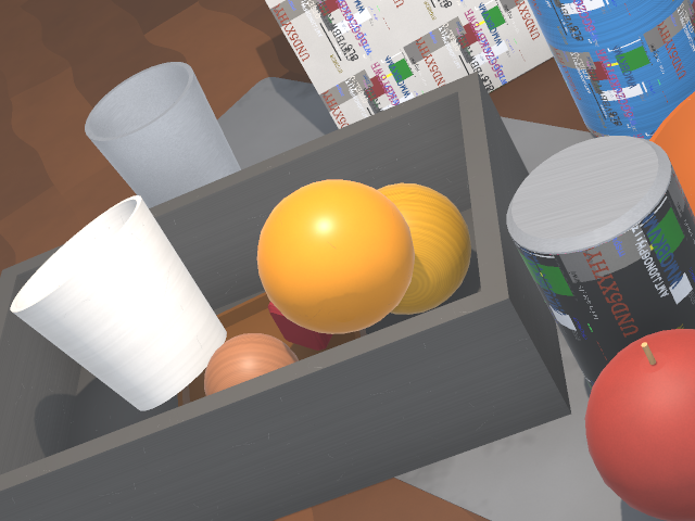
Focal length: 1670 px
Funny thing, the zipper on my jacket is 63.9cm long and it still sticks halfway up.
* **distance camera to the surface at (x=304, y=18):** 96.7cm
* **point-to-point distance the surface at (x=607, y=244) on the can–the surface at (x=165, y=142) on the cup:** 34.1cm
